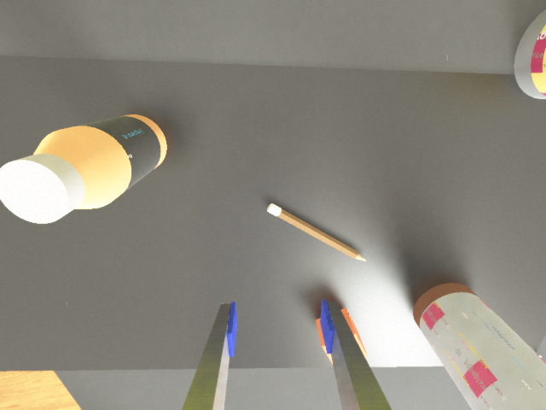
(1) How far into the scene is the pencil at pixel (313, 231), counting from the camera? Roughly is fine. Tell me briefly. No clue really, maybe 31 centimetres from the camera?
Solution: Approximately 26 centimetres.
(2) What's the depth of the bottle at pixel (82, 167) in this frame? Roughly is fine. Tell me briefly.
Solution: Around 14 centimetres.
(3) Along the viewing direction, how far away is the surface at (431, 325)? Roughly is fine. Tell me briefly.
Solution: Depth: 28 centimetres.
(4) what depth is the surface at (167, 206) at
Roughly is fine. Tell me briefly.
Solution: Approximately 26 centimetres.
